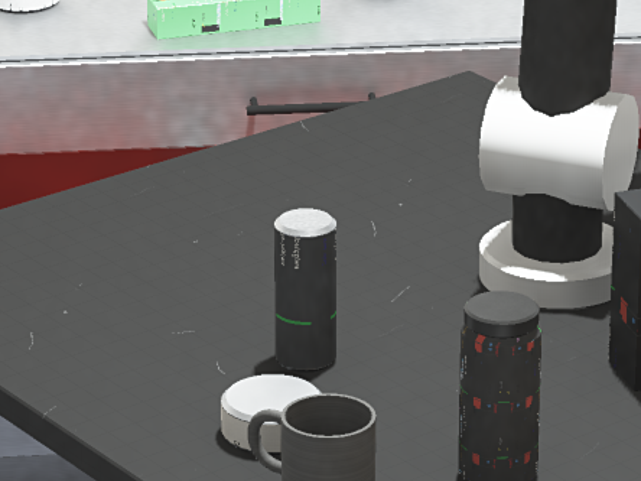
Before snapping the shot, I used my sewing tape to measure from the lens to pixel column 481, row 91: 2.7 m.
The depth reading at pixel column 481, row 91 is 2.7 m.
